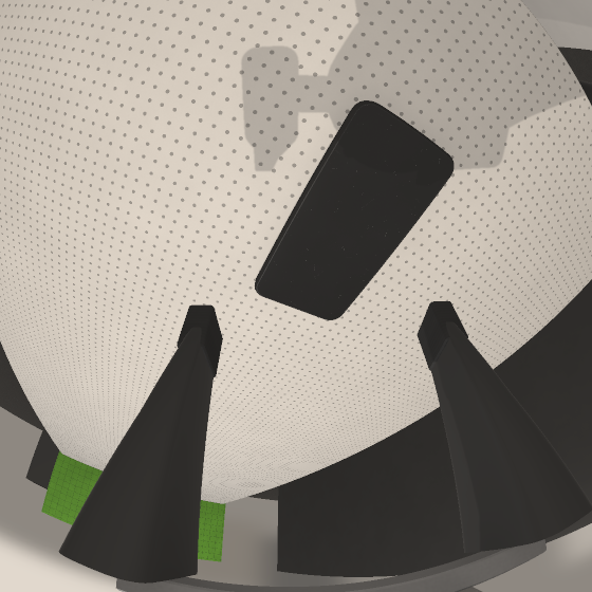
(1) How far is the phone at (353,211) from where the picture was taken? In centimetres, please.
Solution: Estimated at 16.6 centimeters.
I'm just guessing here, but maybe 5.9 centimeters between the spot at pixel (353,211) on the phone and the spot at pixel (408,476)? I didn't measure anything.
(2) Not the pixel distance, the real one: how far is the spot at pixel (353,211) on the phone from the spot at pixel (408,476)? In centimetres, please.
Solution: About 66.7 centimeters.
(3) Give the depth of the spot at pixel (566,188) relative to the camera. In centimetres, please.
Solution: Roughly 14.9 centimeters.
